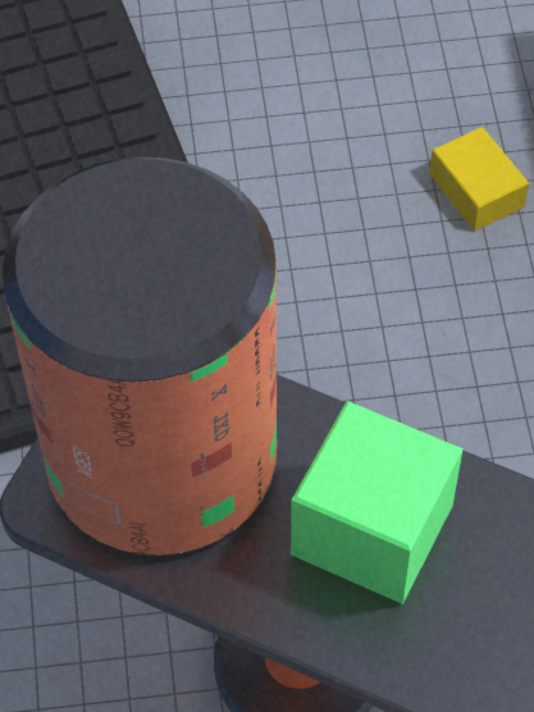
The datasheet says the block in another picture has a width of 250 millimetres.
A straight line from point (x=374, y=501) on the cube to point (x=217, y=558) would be 61 millimetres long.
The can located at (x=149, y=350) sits 463 millimetres from the camera.
